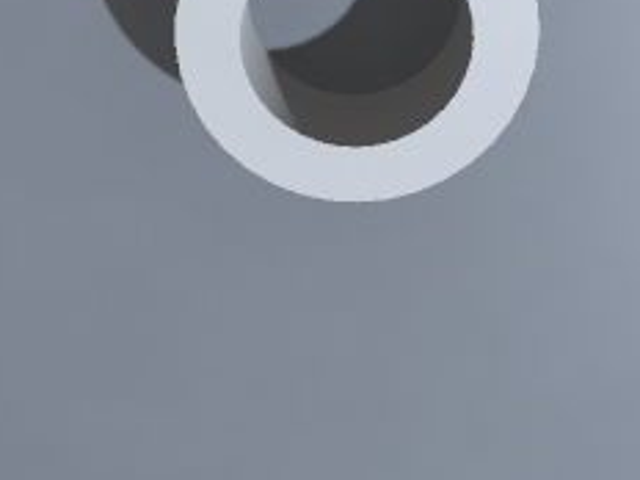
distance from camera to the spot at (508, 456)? That's 237 mm.
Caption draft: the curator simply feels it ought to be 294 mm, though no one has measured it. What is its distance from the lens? 237 mm from the camera.
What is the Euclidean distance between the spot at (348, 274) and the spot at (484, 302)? My estimate is 23 mm.
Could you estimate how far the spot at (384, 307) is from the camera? About 222 mm from the camera.
